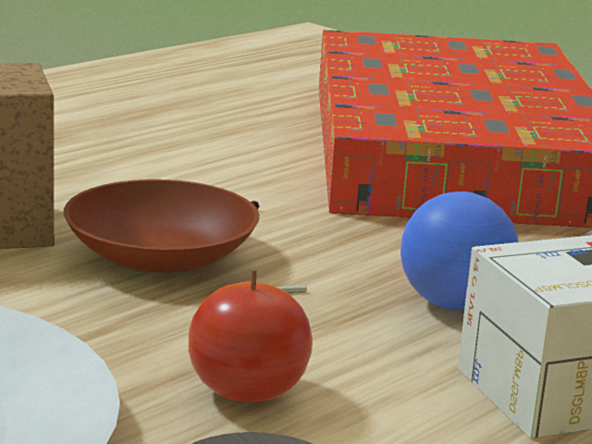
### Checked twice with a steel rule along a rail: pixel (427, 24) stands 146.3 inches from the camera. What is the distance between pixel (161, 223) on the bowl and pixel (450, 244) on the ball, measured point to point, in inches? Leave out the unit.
6.5

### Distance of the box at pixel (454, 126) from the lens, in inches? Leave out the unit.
29.1

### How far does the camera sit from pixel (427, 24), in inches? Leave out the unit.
146.3

